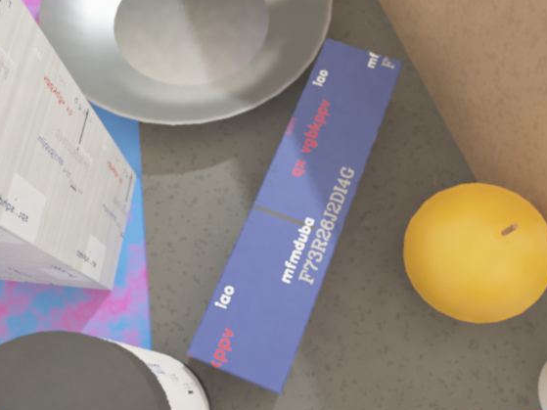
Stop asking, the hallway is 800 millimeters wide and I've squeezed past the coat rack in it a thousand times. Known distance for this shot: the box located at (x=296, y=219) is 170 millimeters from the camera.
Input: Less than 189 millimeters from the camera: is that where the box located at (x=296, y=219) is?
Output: yes
